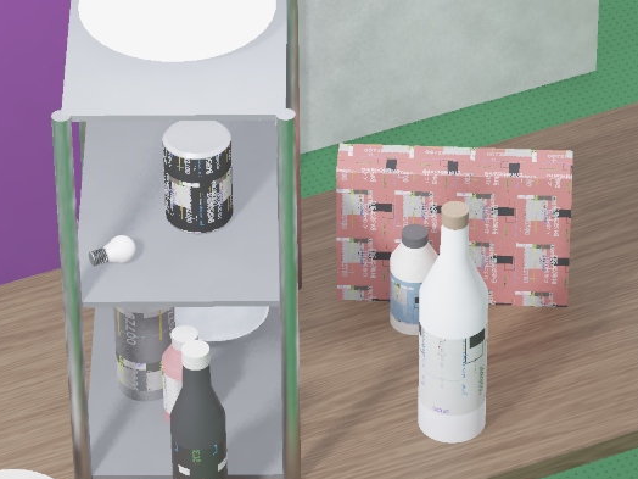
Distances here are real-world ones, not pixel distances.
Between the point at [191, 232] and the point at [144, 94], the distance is 26 centimeters.
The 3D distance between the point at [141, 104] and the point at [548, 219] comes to 64 centimeters.
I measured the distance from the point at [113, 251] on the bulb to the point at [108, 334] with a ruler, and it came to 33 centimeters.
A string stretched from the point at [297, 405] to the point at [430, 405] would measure 18 centimeters.
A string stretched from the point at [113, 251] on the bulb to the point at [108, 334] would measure 33 centimeters.
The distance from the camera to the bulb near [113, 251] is 429 centimeters.
